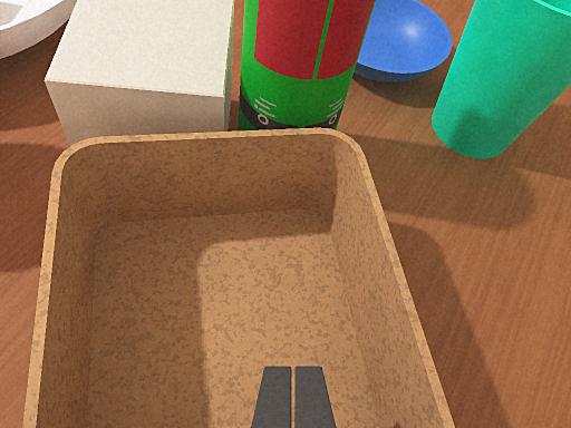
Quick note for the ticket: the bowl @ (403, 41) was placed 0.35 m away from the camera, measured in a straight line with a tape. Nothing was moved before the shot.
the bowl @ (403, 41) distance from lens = 0.35 m.
